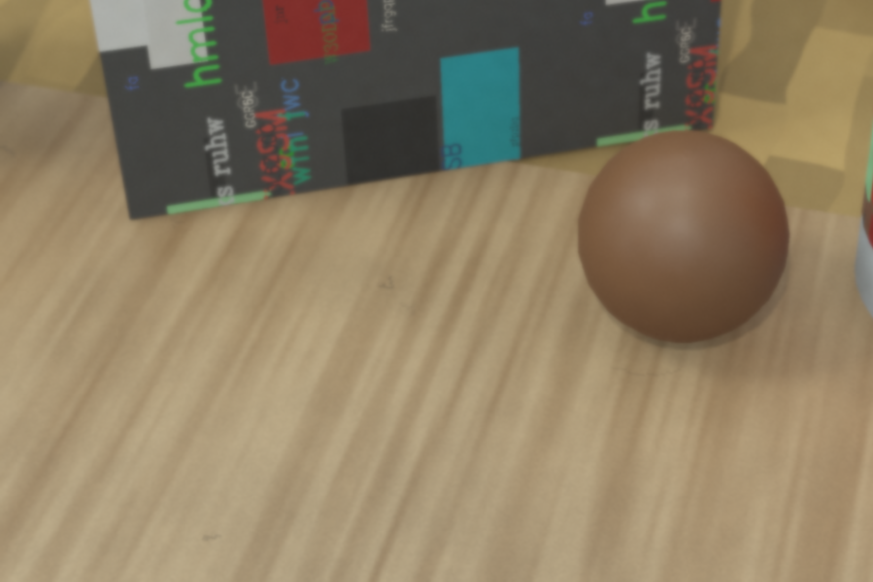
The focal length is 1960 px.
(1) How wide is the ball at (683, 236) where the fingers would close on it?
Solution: ~39 mm
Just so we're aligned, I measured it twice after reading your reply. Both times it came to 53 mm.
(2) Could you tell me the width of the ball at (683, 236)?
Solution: 53 mm
